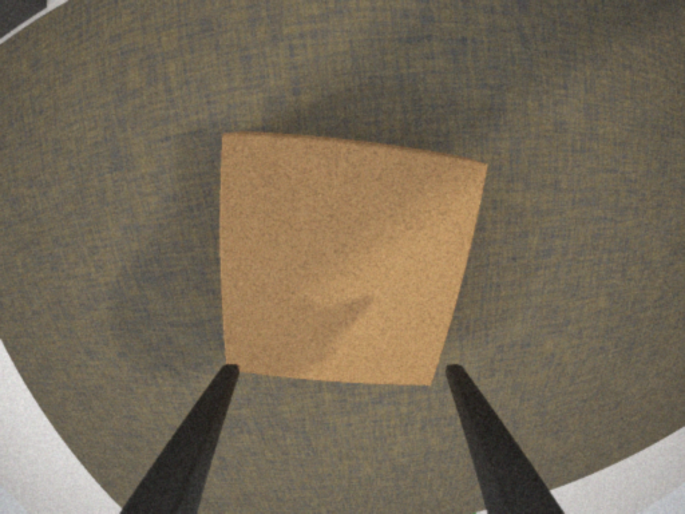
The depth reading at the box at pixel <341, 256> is 15.8 centimeters.
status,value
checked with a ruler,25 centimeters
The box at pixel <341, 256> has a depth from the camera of 25 centimeters.
